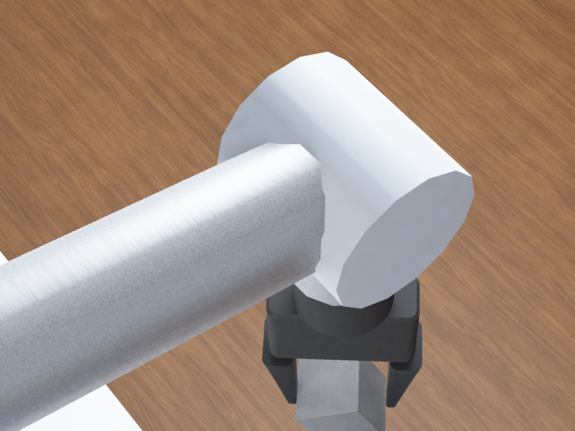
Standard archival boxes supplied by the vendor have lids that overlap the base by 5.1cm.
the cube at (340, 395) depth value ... 83.6cm
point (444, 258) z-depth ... 215.3cm
